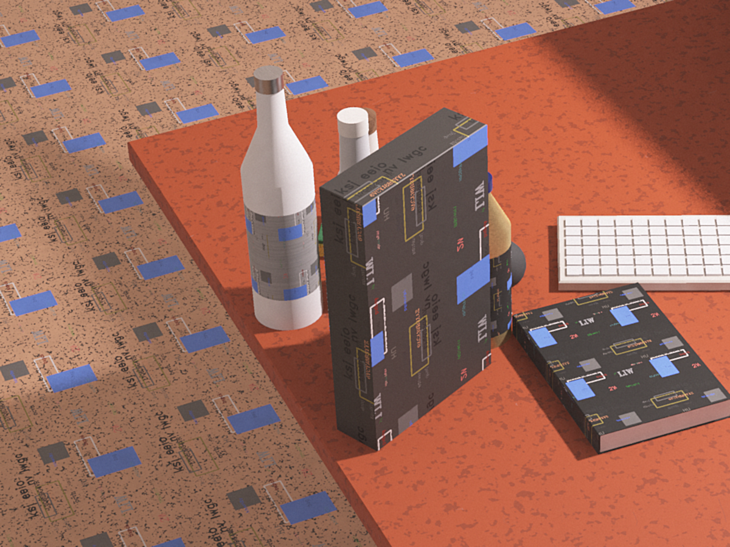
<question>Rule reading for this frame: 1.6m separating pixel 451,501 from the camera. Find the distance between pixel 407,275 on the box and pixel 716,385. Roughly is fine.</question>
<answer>0.3m</answer>
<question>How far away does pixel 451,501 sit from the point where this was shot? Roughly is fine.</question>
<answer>1.6m</answer>
